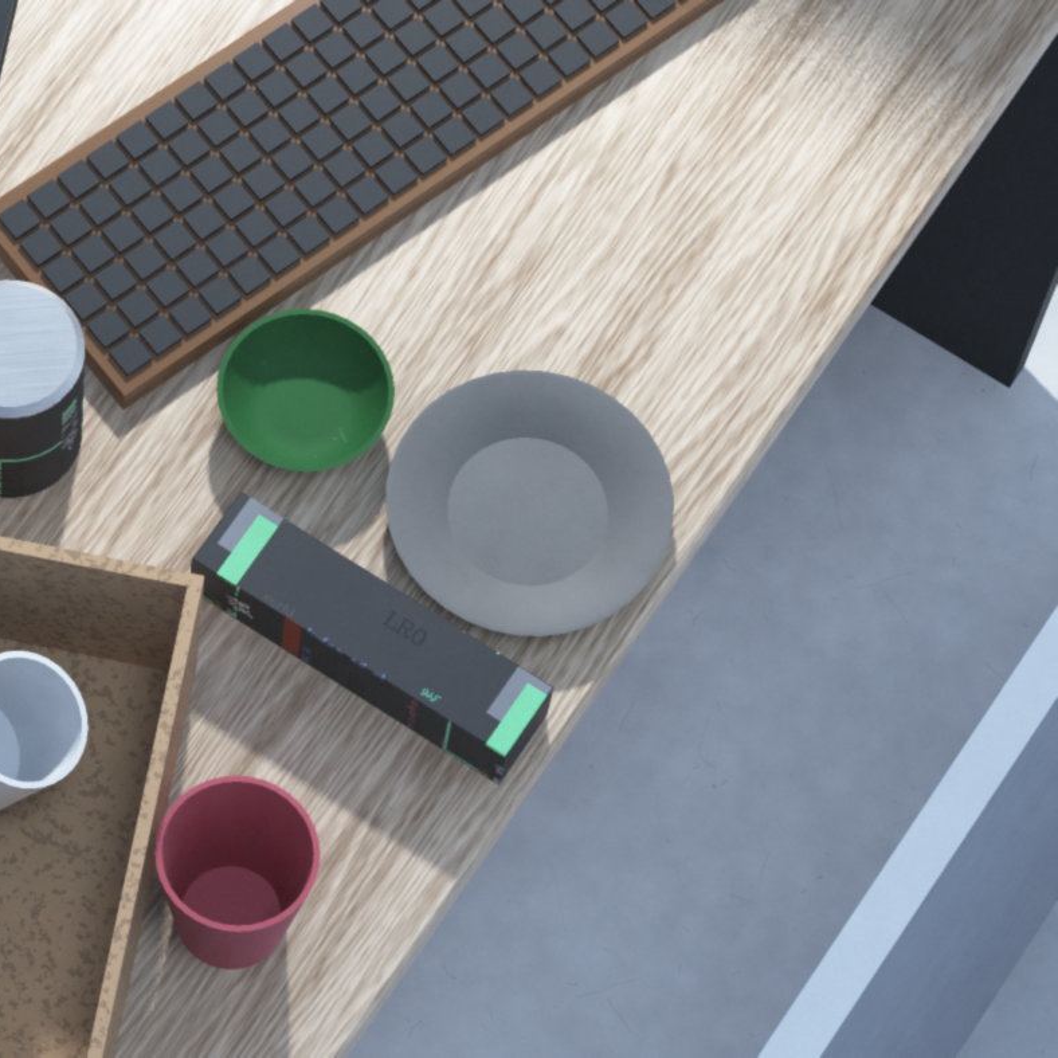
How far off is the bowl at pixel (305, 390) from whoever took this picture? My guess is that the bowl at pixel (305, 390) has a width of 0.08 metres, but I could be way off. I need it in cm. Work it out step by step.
Actual size ≈ 9.0 cm
Edge pixels: (216, 390), (394, 390)
Apparent size = 394 - 216 = 178 px
Focal length ≈ 5710 px
Depth = focal length * actual size / apparent size = 5710 * 9.0 / 178 = 288.7 cm
